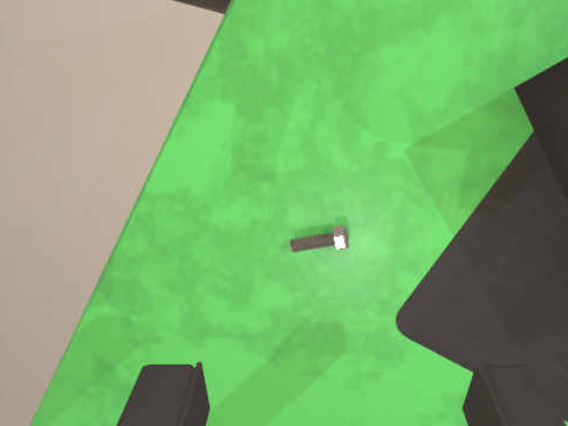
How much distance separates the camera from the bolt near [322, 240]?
About 16.3cm

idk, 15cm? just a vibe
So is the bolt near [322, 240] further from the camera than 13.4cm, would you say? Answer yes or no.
Yes

